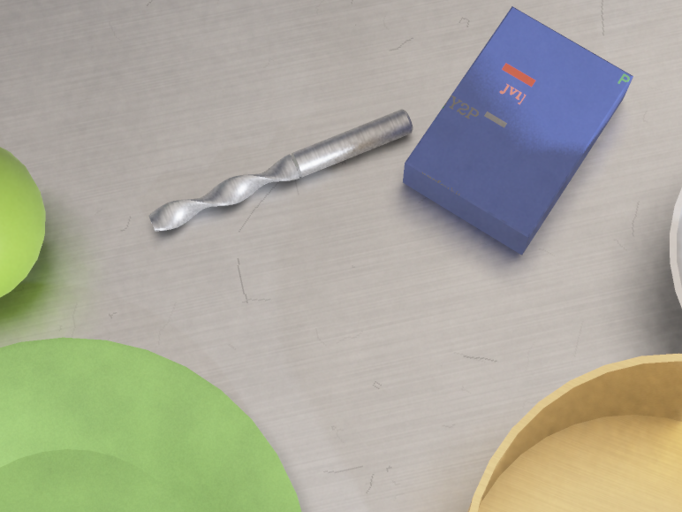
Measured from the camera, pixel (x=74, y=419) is 0.649 m away.
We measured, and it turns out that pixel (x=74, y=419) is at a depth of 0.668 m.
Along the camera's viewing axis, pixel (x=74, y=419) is 0.668 m out.
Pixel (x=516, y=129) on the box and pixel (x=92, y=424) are 0.238 m apart.
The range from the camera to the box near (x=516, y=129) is 0.689 m.
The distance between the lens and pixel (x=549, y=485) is 0.663 m.
